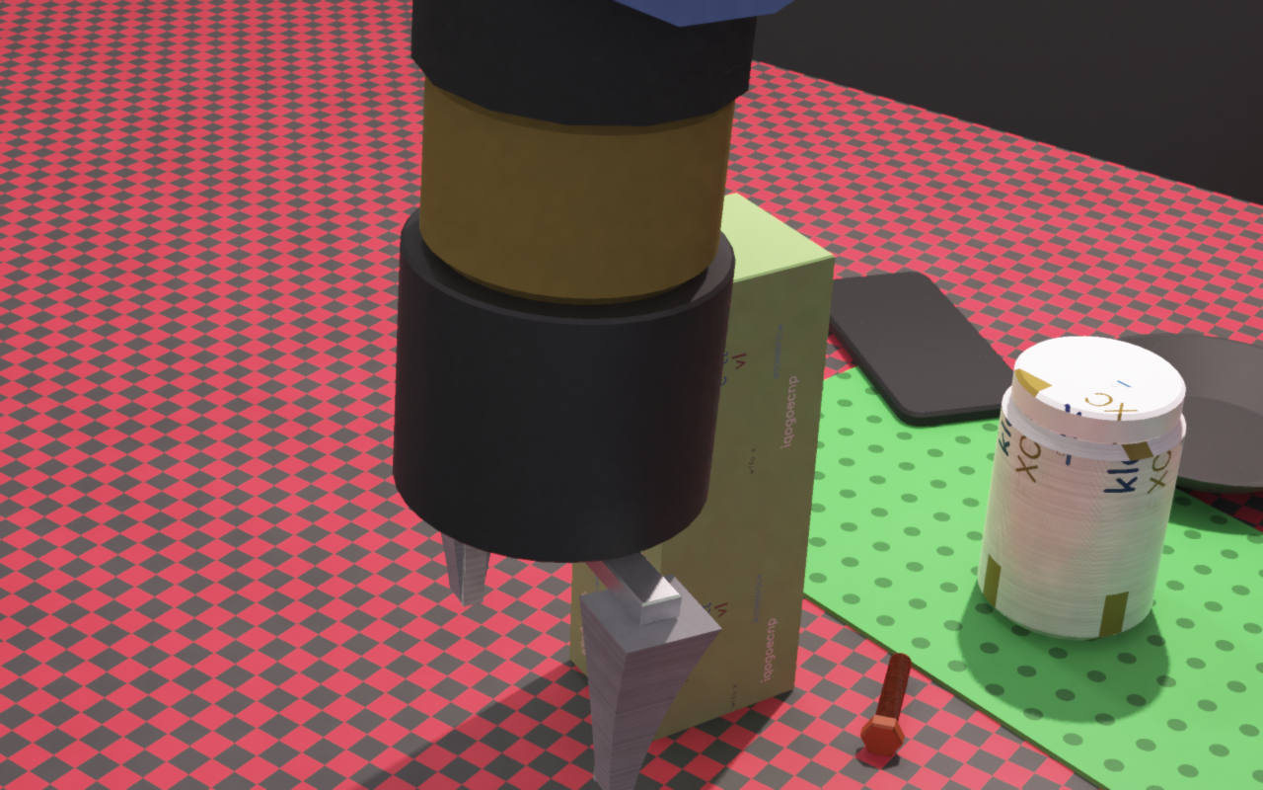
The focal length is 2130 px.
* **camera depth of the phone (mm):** 1169
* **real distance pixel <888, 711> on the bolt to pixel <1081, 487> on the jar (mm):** 127
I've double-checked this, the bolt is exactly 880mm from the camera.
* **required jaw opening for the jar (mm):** 77
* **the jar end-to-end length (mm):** 133
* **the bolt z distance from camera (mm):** 880
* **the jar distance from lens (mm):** 901
